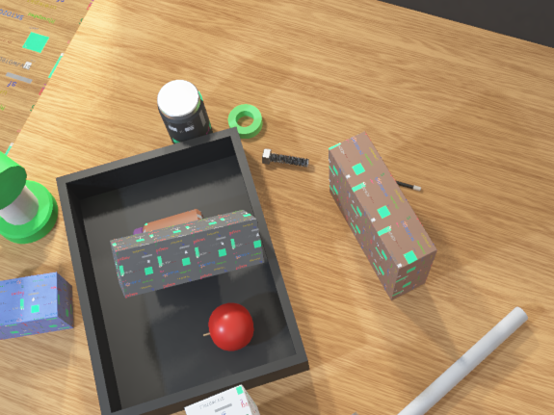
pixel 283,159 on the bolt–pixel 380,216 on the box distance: 26.7 centimeters.
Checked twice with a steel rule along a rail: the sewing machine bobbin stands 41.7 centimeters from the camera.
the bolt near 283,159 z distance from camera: 129.8 centimeters.
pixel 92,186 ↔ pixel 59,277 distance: 16.7 centimeters.
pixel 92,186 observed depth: 128.1 centimeters.
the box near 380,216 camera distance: 108.8 centimeters.
